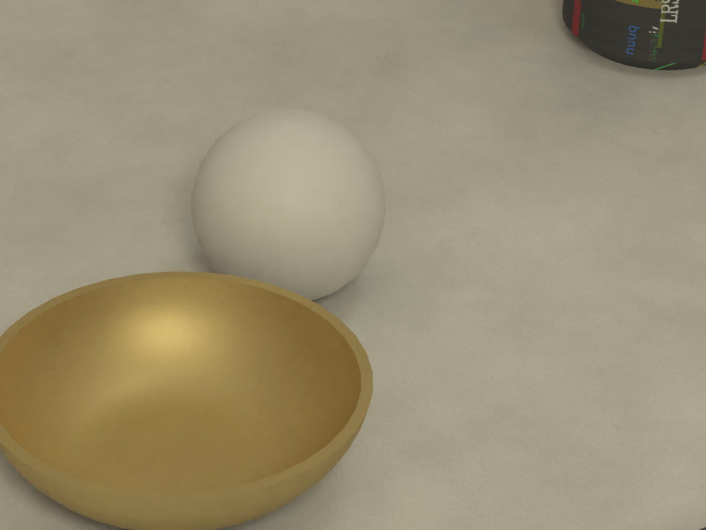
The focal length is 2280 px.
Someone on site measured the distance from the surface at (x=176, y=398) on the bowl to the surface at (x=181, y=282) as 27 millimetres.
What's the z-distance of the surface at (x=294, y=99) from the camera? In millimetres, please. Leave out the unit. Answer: 648
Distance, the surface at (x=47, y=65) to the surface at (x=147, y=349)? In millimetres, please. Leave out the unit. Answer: 163
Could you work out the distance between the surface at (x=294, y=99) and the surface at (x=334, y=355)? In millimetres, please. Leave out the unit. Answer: 156
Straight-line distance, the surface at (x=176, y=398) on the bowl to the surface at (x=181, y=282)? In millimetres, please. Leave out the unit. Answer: 27
